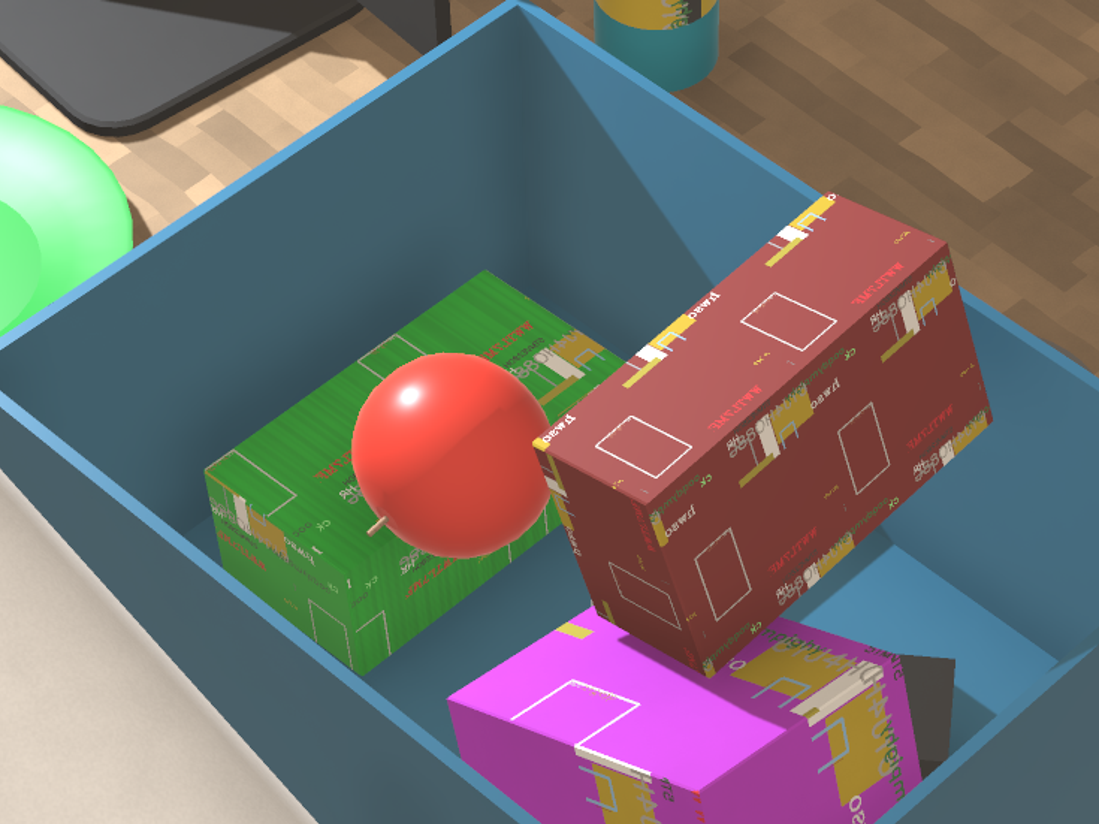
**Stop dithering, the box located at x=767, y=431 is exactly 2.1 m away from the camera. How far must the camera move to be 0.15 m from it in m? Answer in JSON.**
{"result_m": 1.95}

